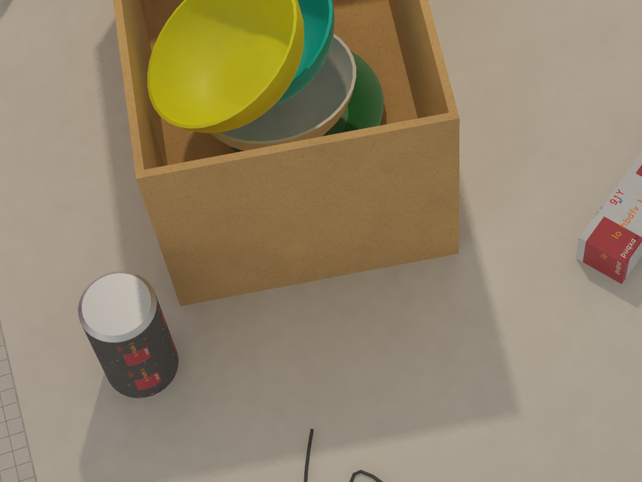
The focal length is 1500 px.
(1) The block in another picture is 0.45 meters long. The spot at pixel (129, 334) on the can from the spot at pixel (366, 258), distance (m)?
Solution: ~0.24 meters
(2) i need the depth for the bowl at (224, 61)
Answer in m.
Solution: ~1.34 meters
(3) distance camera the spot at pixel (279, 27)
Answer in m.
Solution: ~1.32 meters
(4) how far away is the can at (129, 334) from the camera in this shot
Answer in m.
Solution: ~1.23 meters
